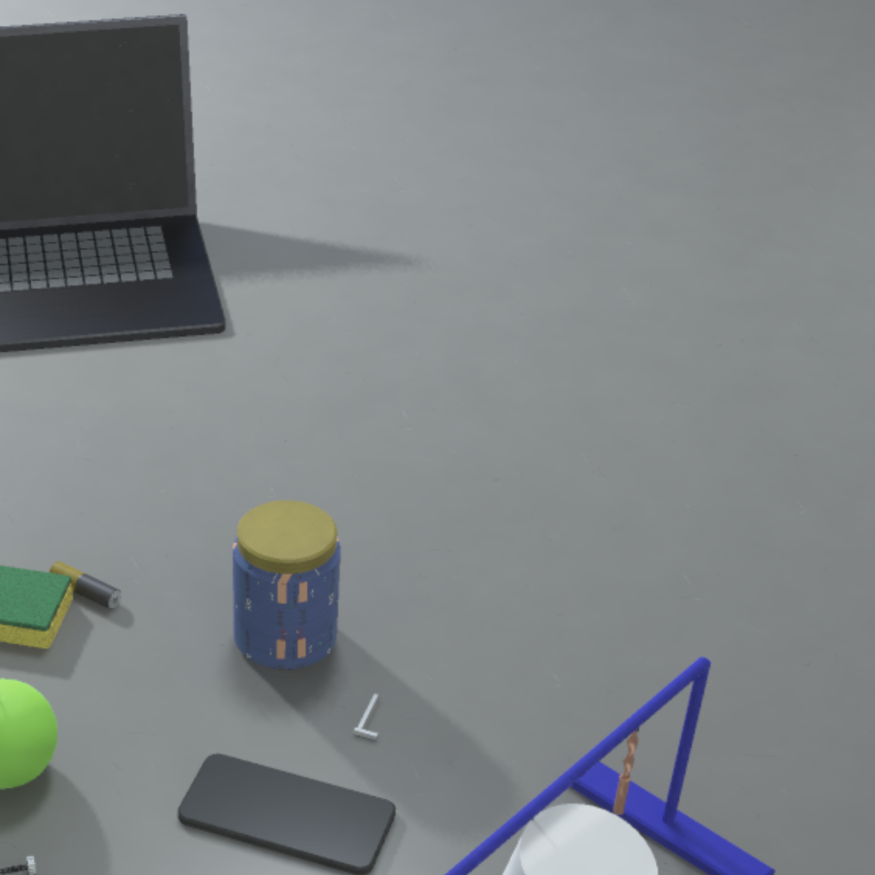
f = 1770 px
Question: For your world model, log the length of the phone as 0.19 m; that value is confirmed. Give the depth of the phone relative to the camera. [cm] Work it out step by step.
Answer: Real size = 19.0 cm (from the question)
Opposite edges: (191, 785), (383, 840)
Apparent size = √((383 - 191)² + (840 - 785)²) = 200 px
Depth = focal length · real size / apparent size = 1770 · 19.0 / 200 = 168.2 cm
